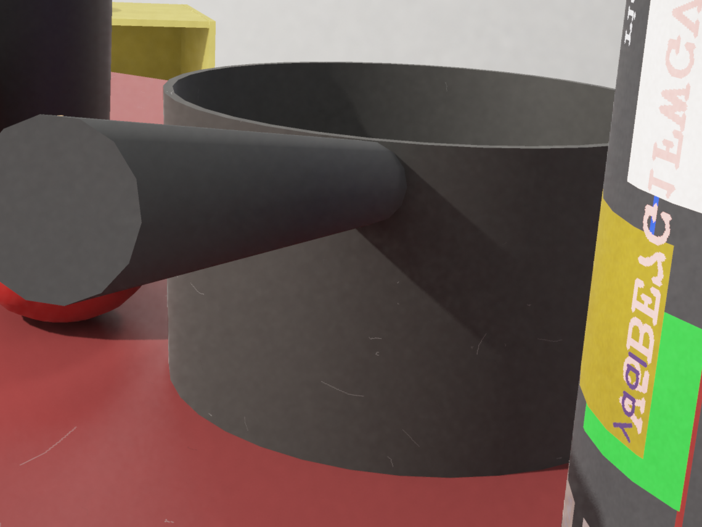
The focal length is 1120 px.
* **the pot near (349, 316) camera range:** 30.4 cm.
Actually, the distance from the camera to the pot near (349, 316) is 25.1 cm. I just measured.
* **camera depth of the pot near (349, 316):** 25.1 cm.
